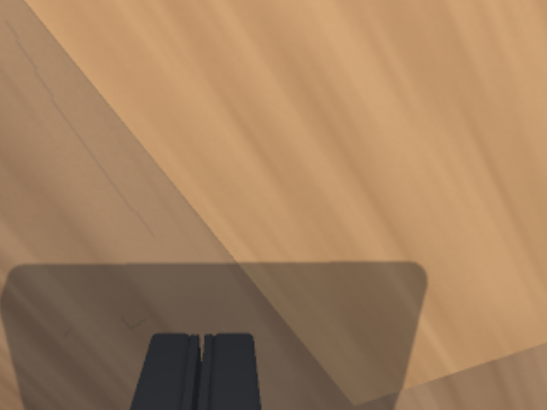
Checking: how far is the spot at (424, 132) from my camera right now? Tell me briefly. The camera depth at the spot at (424, 132) is 9.9 cm.
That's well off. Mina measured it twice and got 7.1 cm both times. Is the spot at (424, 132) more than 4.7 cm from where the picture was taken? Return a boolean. True
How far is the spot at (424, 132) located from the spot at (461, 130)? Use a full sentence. In the real scene, the spot at (424, 132) and the spot at (461, 130) are separated by 0.4 cm, point to point.
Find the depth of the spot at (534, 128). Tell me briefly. The spot at (534, 128) is at a depth of 7.1 cm.
